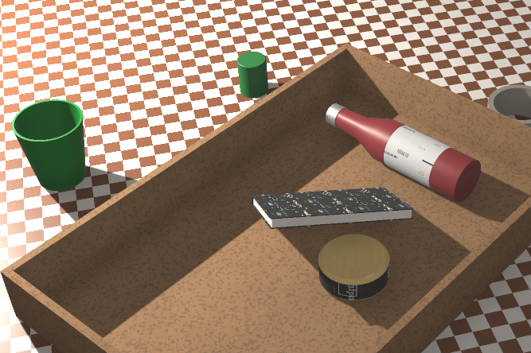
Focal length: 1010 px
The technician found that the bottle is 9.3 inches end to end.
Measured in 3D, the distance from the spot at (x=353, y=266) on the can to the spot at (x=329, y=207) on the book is 3.2 inches.
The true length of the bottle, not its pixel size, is 9.3 inches.
